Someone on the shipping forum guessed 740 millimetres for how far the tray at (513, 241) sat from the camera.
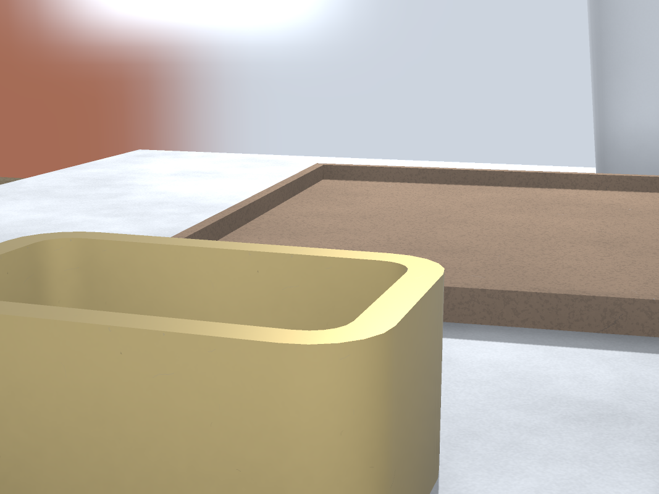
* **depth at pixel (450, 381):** 263 millimetres
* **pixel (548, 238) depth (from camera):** 414 millimetres
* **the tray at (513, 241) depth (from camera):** 406 millimetres
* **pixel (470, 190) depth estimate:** 530 millimetres
